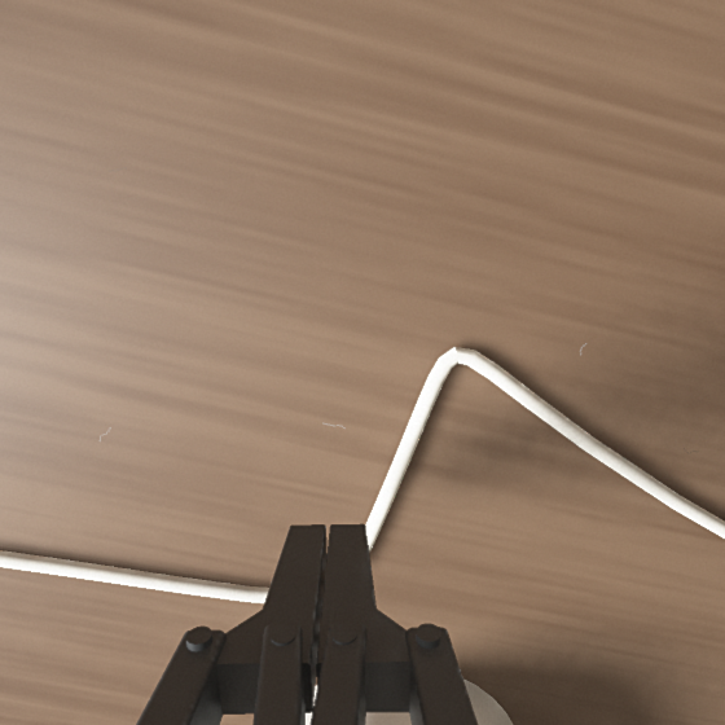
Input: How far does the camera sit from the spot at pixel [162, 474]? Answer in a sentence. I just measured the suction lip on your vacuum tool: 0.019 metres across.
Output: Its depth is about 0.172 metres.
